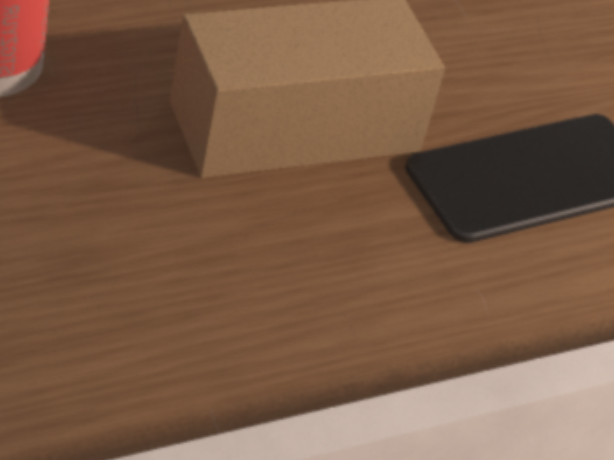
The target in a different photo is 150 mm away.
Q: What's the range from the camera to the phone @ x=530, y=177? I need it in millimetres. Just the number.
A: 1069
